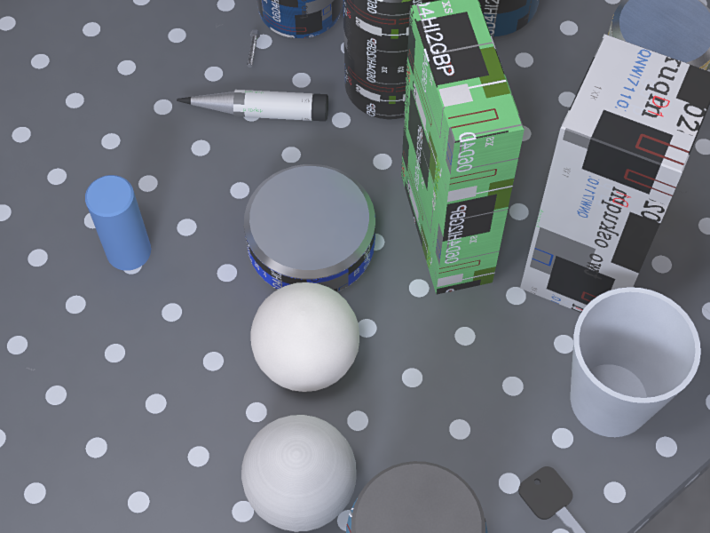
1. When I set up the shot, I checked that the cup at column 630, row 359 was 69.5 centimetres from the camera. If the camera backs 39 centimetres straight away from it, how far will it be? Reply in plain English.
Going by the figure you gave, it's 108.5 centimetres.
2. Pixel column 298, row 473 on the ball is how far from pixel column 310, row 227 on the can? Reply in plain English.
I get 15.7 centimetres.
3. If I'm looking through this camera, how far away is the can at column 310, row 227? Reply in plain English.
The depth is 71.5 centimetres.
